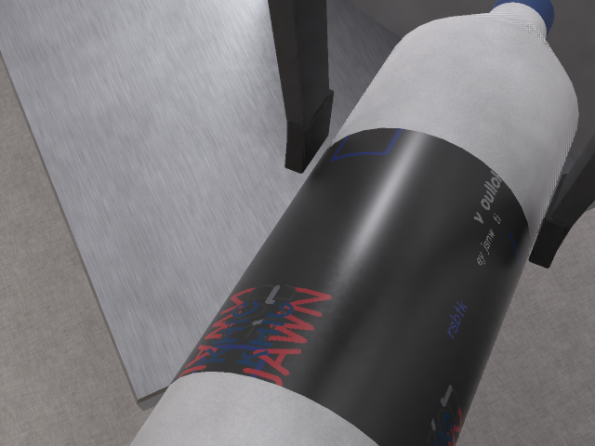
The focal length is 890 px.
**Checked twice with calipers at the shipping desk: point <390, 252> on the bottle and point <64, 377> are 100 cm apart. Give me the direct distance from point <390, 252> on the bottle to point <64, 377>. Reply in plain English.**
No need to estimate: it's 100 cm.

